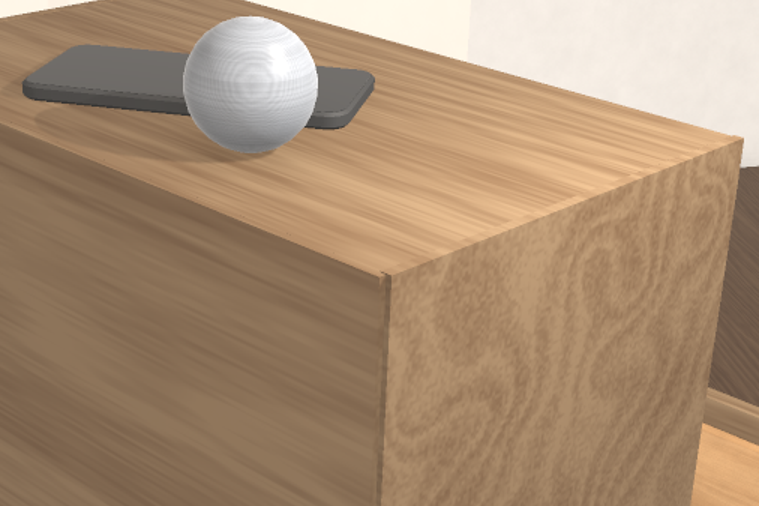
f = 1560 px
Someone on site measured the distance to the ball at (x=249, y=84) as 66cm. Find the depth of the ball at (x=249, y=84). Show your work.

Depth ≈ 66.0 cm (your figure)
Answer: 66.0 cm
